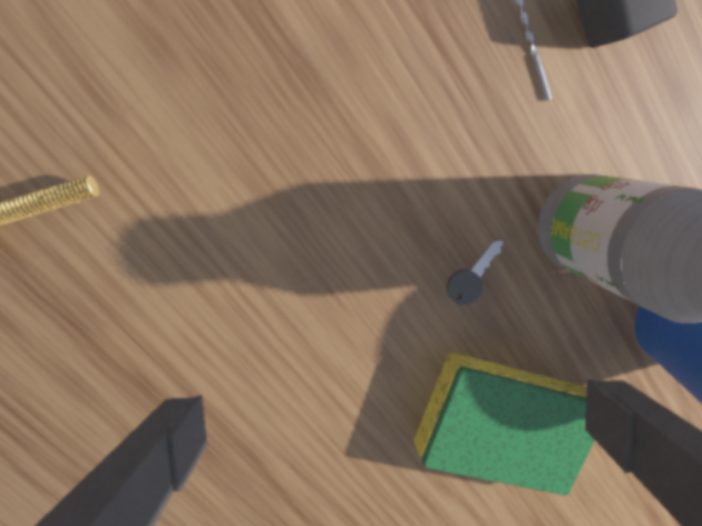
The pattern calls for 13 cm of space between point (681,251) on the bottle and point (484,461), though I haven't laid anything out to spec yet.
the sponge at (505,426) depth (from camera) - 27.8 cm
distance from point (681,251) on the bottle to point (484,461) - 16 cm
